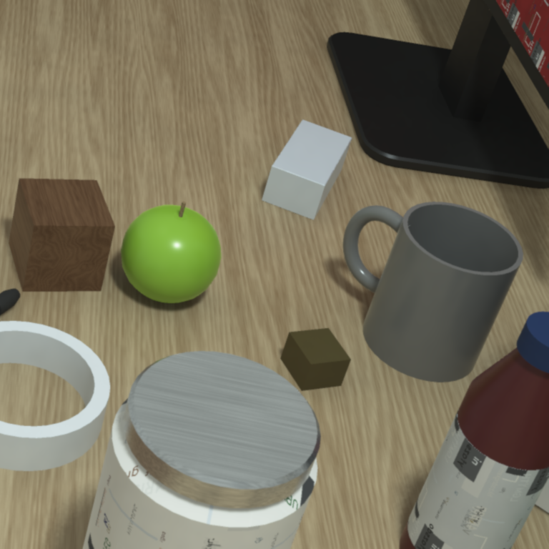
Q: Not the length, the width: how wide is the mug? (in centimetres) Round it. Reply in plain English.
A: Looks like 11 cm.
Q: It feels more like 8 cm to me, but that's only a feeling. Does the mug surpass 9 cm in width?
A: Yes
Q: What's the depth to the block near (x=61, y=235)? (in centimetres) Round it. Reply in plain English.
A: I'd estimate 76 cm.
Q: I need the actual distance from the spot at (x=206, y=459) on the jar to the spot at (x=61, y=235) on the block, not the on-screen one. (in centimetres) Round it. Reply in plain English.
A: Looks like 28 cm.
